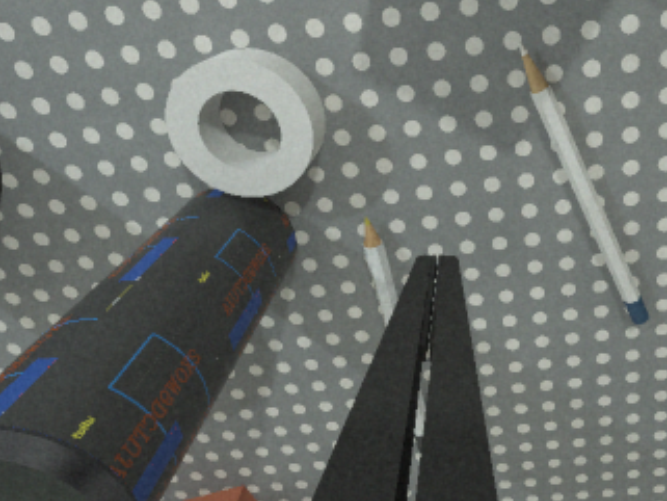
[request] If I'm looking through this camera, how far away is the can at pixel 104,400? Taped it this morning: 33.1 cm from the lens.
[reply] 33.1 cm from the camera.
